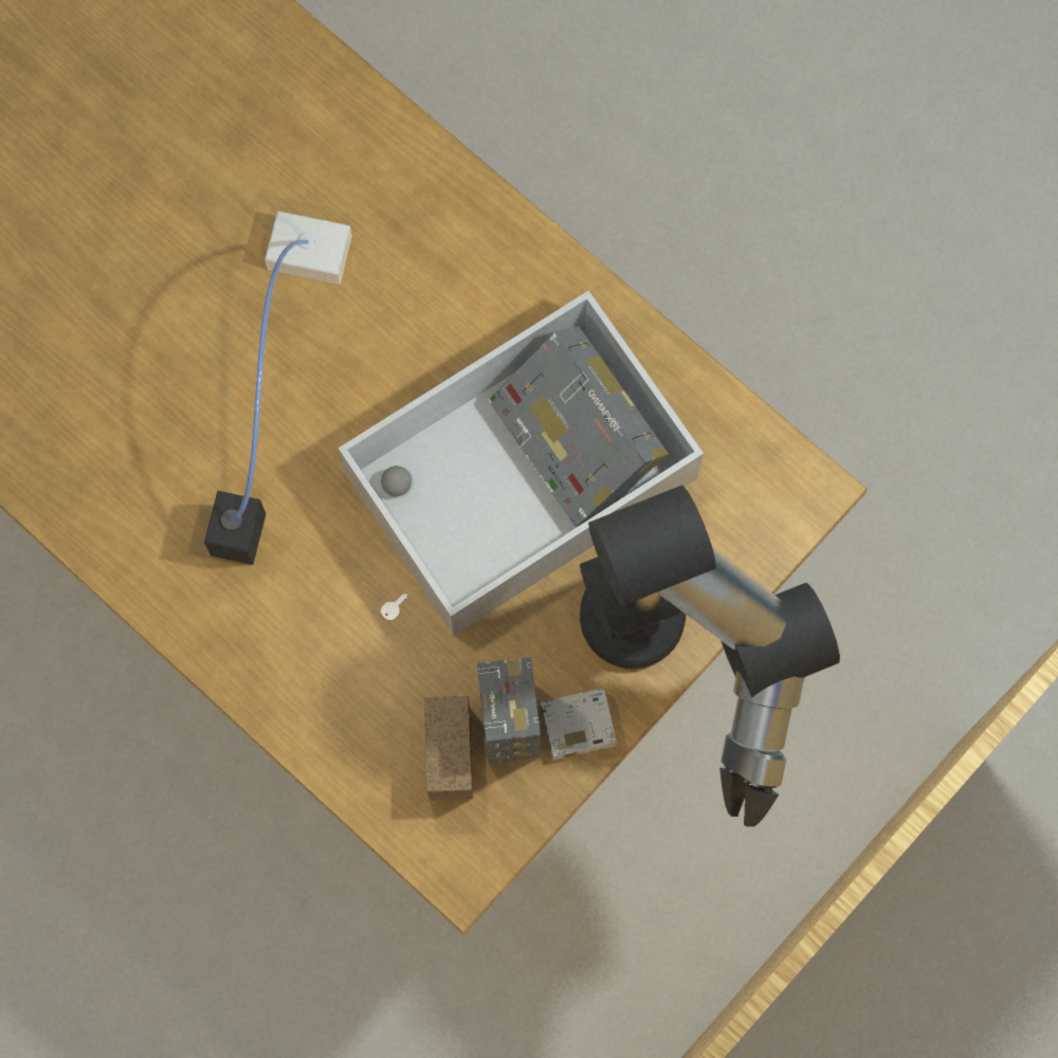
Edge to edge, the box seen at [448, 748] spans 0.06 m.
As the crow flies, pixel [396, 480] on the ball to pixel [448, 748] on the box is 0.36 m.
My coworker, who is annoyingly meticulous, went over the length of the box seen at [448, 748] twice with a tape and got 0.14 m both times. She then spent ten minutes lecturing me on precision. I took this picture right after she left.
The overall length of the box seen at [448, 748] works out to 0.14 m.
